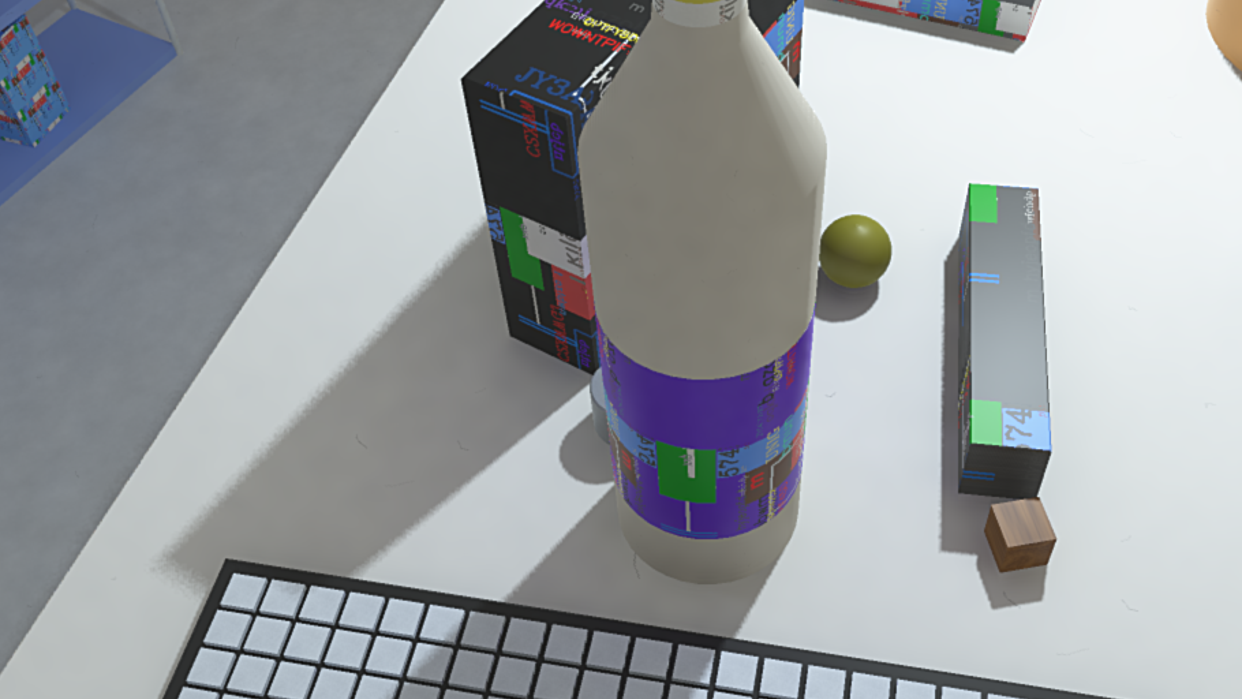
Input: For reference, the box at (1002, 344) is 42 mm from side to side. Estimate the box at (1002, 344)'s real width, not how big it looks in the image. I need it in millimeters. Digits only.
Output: 42
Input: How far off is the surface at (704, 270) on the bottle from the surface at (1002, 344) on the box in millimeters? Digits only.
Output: 253
